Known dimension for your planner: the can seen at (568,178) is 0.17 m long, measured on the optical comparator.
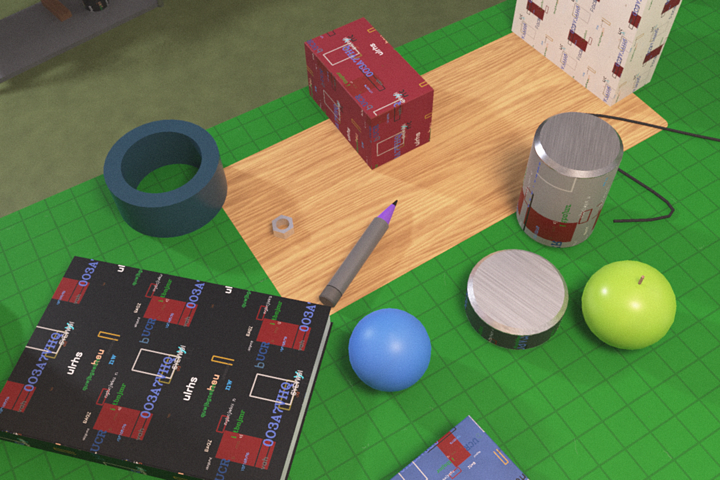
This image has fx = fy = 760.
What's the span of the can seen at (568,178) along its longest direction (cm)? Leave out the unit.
17
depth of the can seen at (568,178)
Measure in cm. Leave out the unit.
84.5
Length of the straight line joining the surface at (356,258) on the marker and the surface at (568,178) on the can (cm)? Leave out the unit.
26.7
